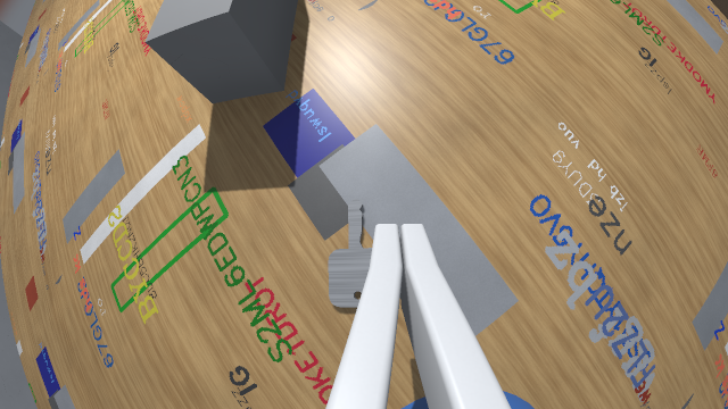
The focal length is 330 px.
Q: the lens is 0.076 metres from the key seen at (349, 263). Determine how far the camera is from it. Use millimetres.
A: 76 mm
